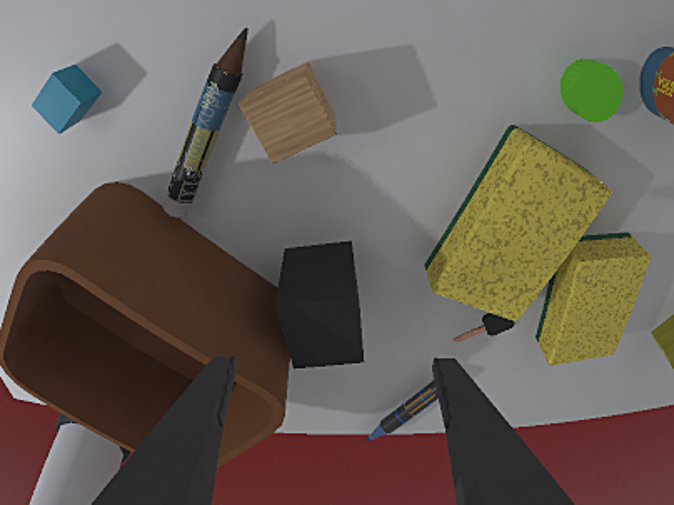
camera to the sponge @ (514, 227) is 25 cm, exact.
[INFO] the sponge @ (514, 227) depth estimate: 25 cm
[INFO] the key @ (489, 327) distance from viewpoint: 33 cm
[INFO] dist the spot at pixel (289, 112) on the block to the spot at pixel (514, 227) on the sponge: 15 cm
